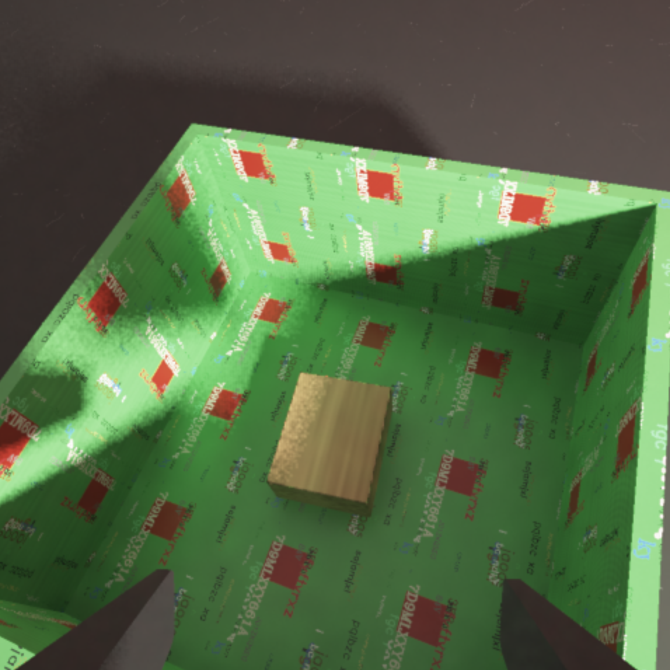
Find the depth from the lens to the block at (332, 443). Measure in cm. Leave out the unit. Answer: 19.7
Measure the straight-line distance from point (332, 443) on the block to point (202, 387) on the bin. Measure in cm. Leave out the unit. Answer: 7.2
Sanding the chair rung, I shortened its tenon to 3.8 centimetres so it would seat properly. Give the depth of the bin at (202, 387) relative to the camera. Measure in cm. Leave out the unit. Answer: 23.8
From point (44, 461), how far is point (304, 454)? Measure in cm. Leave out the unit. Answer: 8.4
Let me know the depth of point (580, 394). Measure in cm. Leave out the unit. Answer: 20.7
